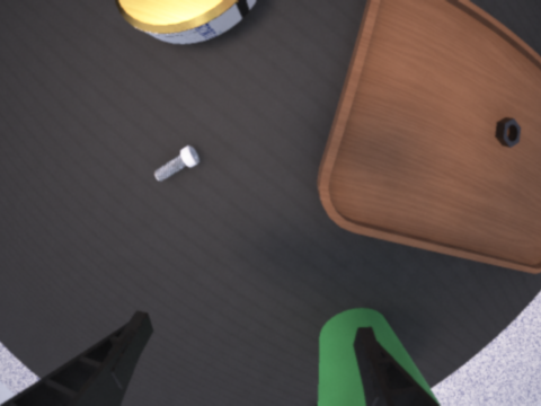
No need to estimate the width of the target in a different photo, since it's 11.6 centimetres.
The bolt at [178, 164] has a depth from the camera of 16.1 centimetres.
